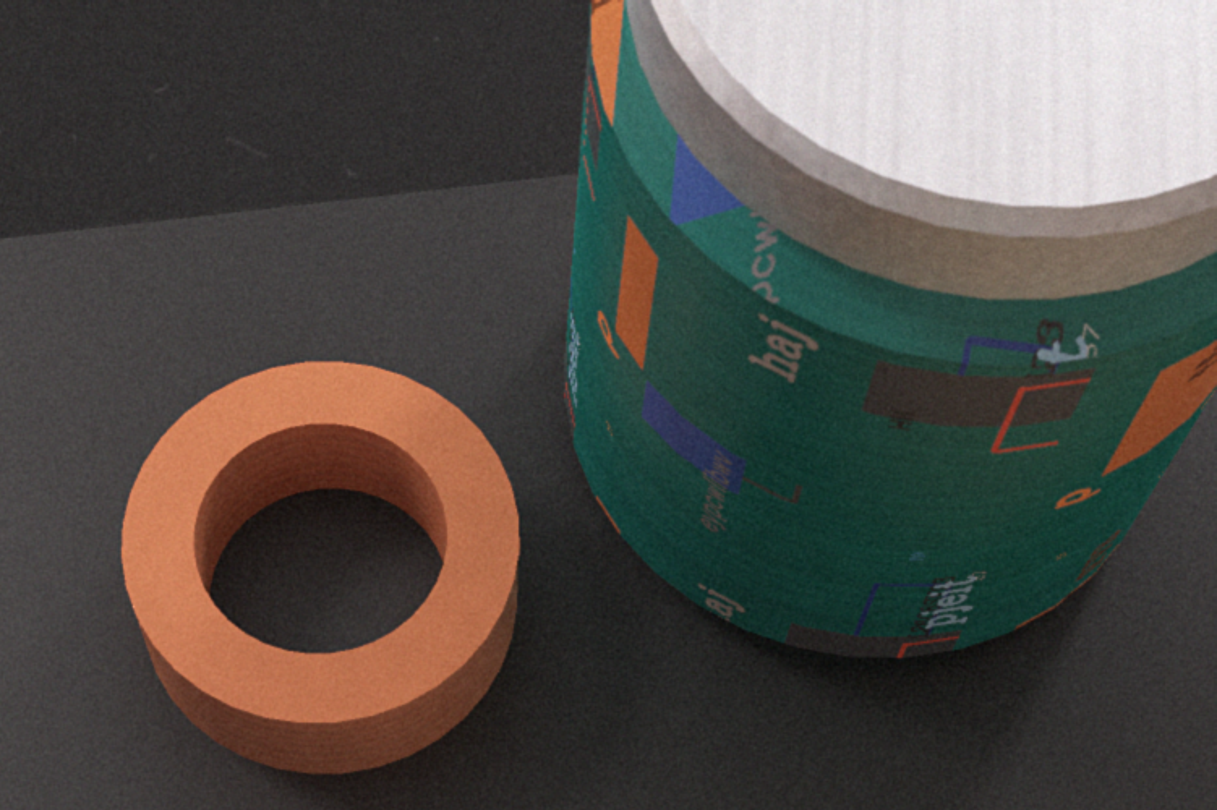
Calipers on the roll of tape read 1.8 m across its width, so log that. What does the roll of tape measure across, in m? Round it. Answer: I think there's been a mix-up: it looks like 0.05 m, not 1.8 m.
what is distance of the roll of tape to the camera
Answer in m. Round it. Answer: 0.3 m
